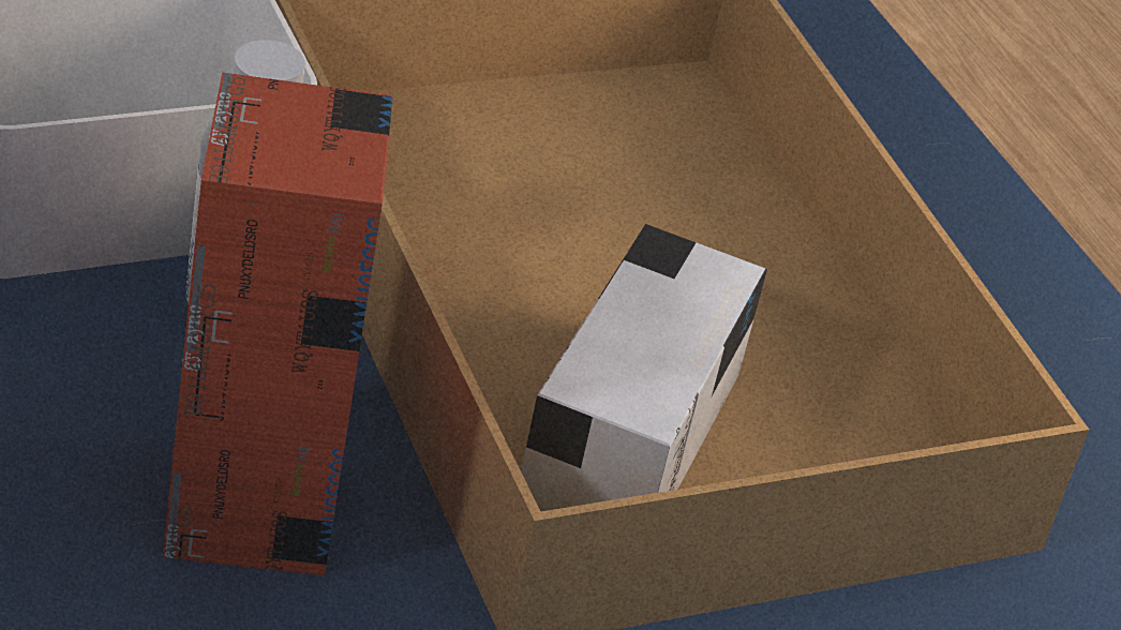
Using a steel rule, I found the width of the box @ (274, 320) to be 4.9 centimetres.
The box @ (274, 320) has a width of 4.9 centimetres.
